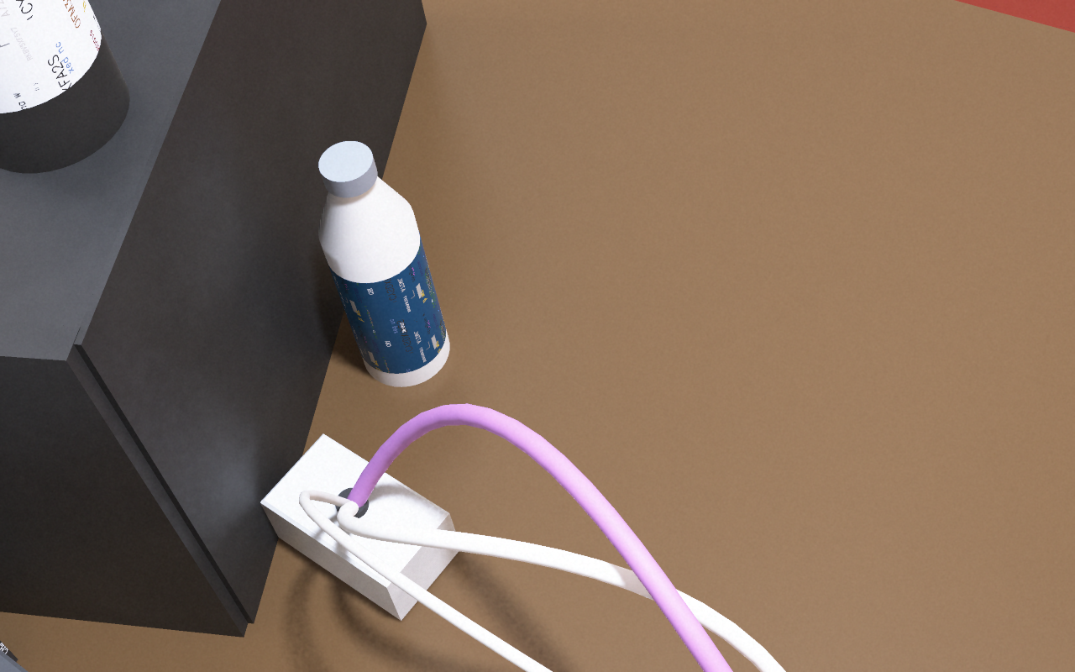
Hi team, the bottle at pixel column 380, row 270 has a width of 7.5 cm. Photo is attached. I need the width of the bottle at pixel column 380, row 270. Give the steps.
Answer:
True size = 7.5 cm (given)
Answer: 7.5 cm
